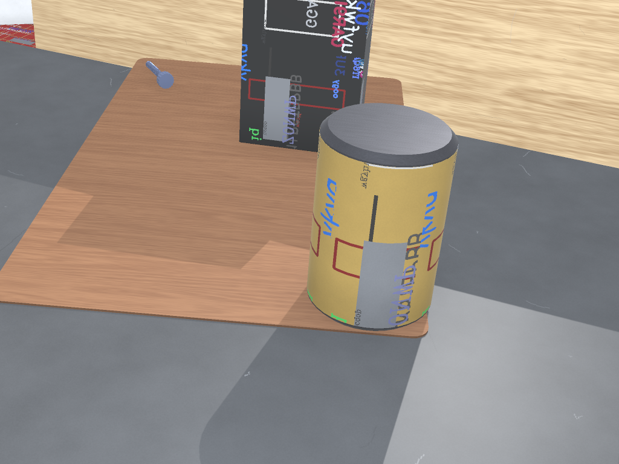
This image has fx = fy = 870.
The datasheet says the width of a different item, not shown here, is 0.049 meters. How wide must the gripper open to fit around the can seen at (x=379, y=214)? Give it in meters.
0.072
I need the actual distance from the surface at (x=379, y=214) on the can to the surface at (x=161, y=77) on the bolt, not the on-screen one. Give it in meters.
0.381
